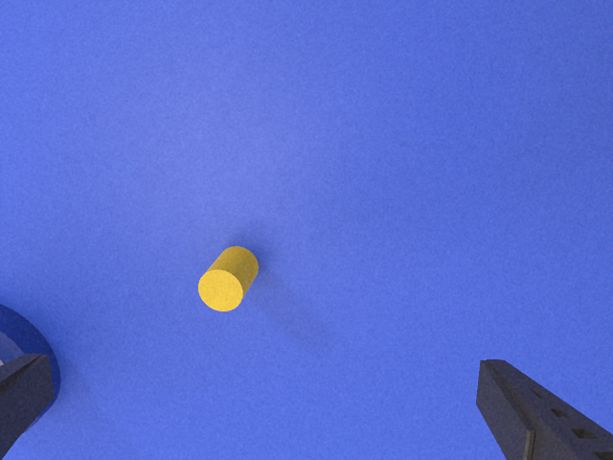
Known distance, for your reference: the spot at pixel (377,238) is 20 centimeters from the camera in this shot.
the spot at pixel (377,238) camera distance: 20 centimeters
